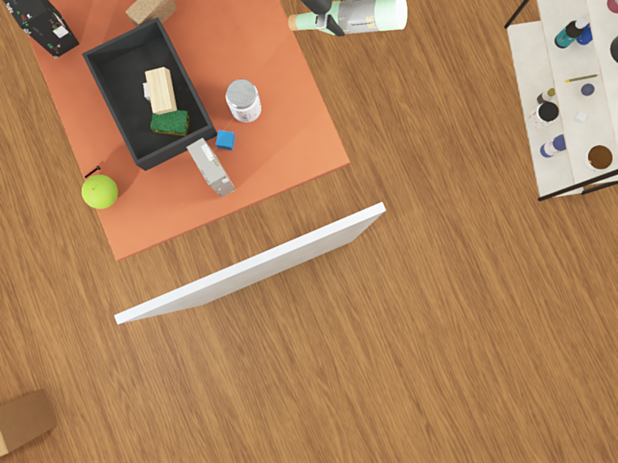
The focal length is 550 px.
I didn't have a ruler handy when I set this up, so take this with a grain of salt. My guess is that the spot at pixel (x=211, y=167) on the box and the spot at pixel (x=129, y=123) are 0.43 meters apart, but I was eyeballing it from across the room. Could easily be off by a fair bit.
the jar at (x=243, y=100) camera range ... 1.246 meters
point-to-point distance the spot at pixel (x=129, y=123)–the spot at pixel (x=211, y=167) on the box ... 0.331 meters
